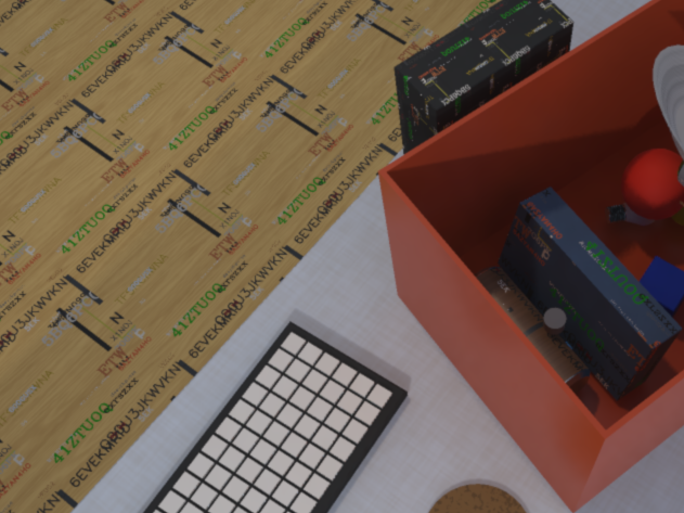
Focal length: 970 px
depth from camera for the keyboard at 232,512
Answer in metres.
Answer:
0.831 m
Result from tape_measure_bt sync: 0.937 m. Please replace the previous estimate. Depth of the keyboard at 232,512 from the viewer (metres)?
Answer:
0.937 m
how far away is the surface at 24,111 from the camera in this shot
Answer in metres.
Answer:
2.097 m
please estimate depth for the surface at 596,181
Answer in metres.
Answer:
1.07 m
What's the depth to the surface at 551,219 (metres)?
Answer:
0.932 m
